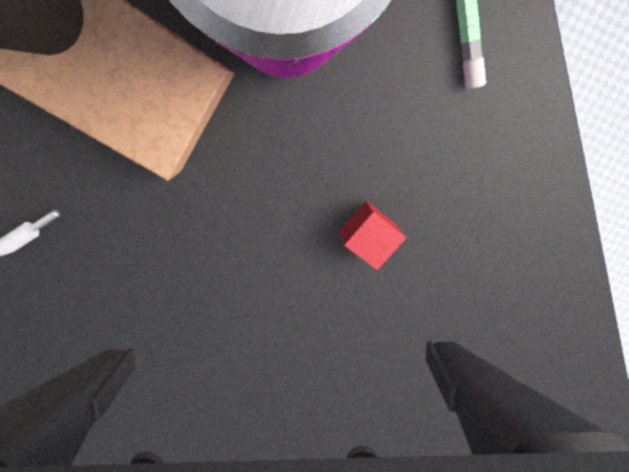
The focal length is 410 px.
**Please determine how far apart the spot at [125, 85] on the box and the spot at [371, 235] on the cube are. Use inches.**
About 5.2 inches.

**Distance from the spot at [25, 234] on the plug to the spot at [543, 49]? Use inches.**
I get 11.1 inches.

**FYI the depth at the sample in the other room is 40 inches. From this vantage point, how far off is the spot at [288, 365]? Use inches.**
Maybe 10.2 inches.

